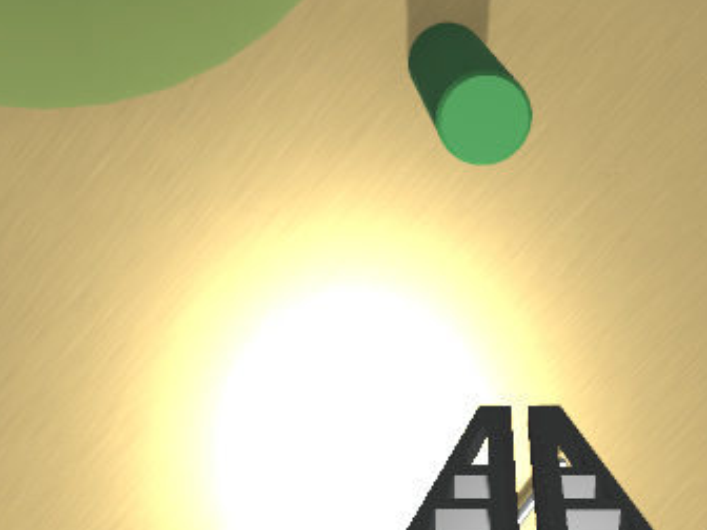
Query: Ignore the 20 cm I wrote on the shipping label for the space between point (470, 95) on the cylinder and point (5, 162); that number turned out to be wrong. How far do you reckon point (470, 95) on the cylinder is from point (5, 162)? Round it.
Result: approx. 15 cm
